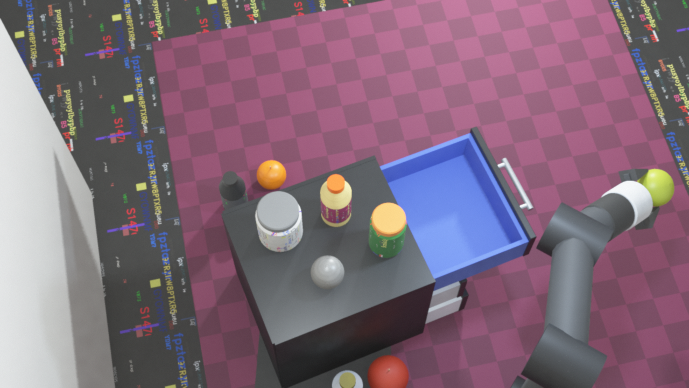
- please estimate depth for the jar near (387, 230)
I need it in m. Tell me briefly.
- The jar near (387, 230) sits about 1.61 m away.
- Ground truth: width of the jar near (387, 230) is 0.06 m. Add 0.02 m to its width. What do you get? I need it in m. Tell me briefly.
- It works out to 0.08 m.
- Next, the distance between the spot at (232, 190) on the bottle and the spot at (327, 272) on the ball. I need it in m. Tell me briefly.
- It comes to 0.41 m.
